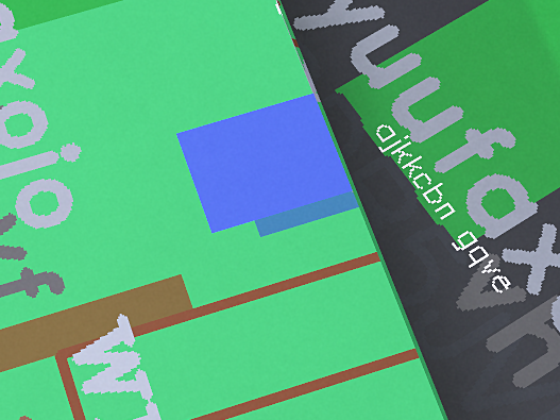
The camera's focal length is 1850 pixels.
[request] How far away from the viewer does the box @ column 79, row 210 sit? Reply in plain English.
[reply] The depth of the box @ column 79, row 210 is 300 mm.
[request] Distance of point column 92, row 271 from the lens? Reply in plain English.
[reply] In camera coordinates, point column 92, row 271 has a depth of 296 mm.
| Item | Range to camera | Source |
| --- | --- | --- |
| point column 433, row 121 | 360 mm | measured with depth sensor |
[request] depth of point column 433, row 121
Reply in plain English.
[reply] The distance between the lens and point column 433, row 121 is 360 mm.
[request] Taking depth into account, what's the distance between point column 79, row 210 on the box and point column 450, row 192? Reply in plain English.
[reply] The segment joining point column 79, row 210 on the box and point column 450, row 192 has a length of 82 mm.
